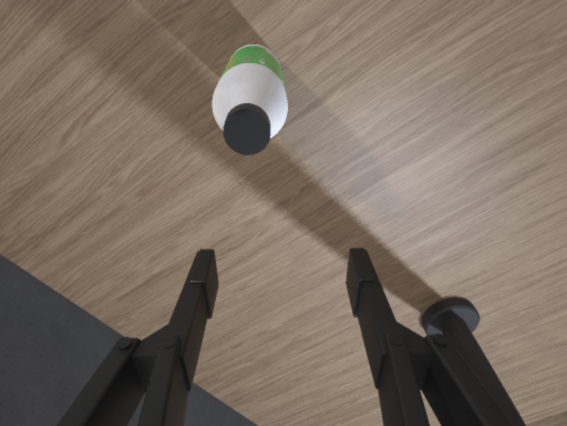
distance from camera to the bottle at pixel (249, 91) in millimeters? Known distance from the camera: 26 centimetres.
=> 260
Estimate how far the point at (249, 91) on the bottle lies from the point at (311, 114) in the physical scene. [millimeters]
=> 194
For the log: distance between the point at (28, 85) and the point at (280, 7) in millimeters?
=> 304
